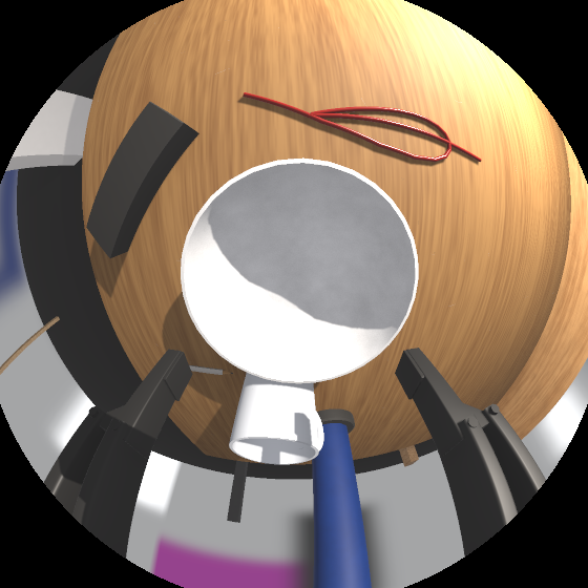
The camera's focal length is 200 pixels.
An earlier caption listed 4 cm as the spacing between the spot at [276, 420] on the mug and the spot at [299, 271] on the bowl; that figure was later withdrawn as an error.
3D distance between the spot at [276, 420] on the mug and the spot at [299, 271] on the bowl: 13 cm
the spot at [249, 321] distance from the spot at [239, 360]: 4 cm
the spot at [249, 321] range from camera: 18 cm
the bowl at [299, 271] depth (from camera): 17 cm
